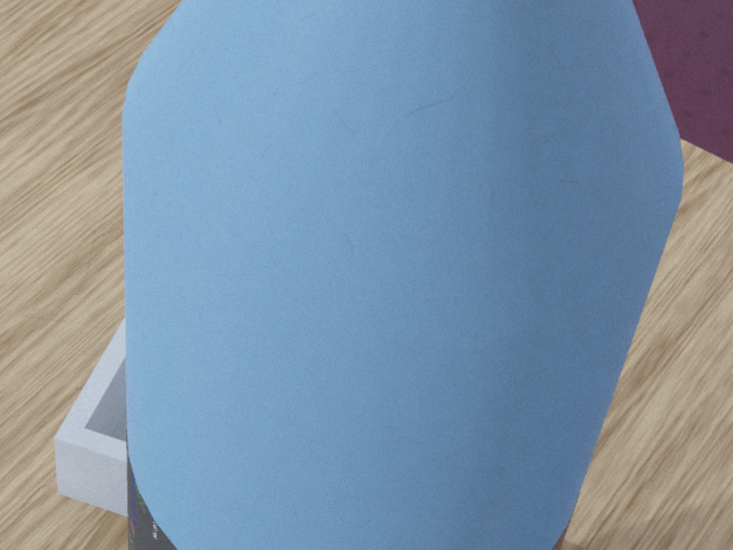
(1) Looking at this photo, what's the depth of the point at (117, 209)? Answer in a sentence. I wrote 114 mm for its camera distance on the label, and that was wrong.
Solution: Relative to the camera, the point at (117, 209) sits at a depth of 553 mm.
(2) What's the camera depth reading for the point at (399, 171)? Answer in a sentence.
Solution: Along the camera's viewing axis, the point at (399, 171) is 207 mm out.
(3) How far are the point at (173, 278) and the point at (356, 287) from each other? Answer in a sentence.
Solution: The 3D distance between the point at (173, 278) and the point at (356, 287) comes to 32 mm.
